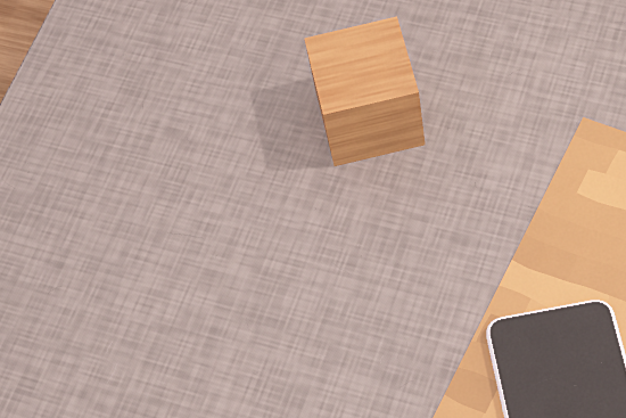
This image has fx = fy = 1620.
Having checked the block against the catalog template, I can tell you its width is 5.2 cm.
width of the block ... 5.2 cm.
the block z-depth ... 85.9 cm.
